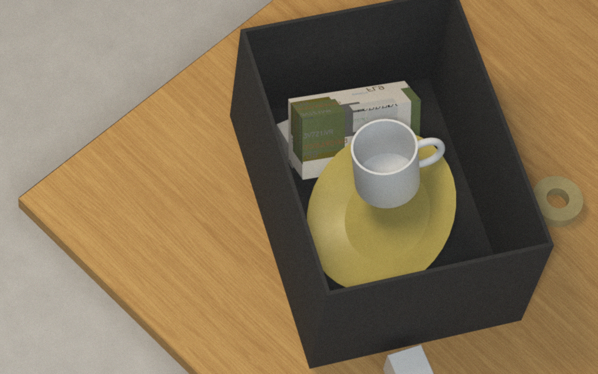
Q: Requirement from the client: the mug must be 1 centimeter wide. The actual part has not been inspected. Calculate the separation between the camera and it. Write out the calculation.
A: True size ~ 9.8 cm
Edges: (351, 148), (419, 178)
Size in pixels = sqrt((419 - 351)**2 + (178 - 148)**2) = 74 px
Focal length ~ 2060 px
Distance from the camera = focal length * true size / size in pixels = 2060 * 9.8 / 74 = 272.8 cm
